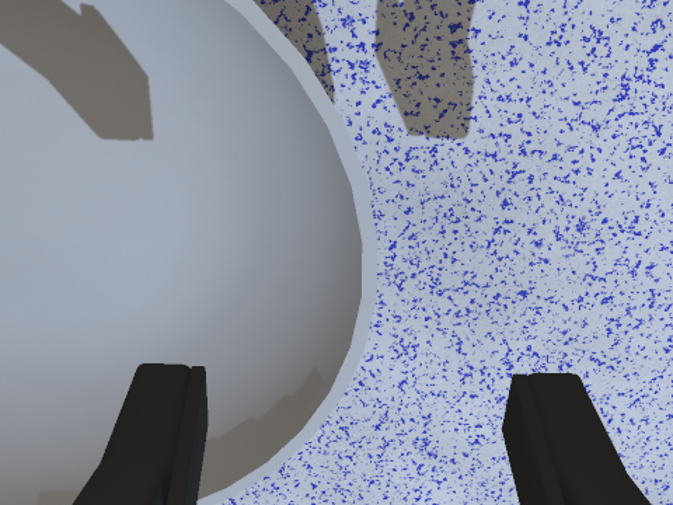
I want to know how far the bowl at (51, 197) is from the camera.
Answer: about 0.19m
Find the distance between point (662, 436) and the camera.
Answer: about 0.23m
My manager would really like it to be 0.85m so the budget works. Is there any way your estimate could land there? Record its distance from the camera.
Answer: about 0.23m
